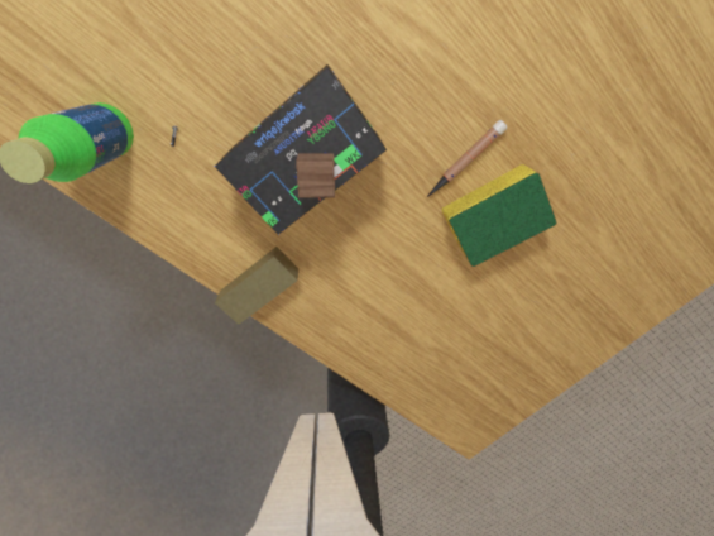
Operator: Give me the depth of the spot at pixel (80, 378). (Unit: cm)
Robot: 65.6 cm
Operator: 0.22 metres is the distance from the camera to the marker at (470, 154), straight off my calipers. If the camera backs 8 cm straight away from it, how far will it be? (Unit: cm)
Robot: 30 cm
